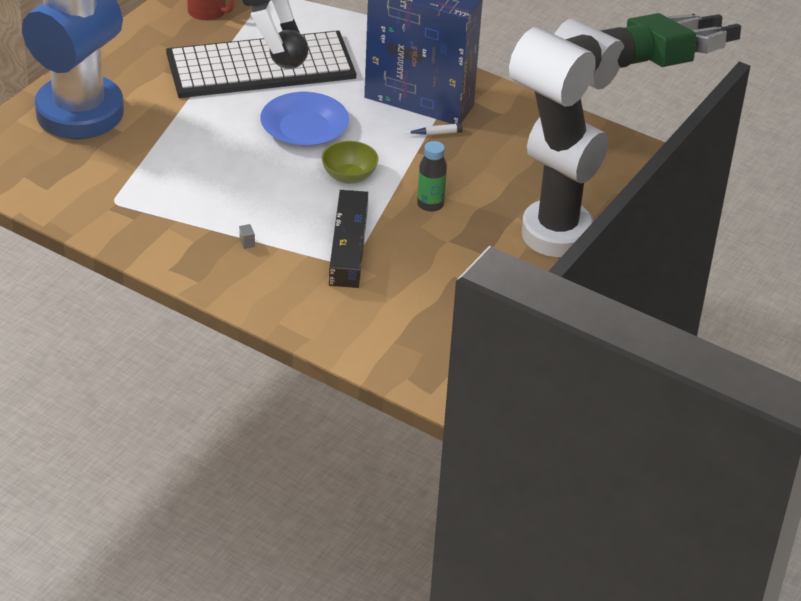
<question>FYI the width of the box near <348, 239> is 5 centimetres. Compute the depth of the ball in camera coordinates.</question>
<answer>301 centimetres</answer>
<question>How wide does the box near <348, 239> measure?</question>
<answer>5 centimetres</answer>
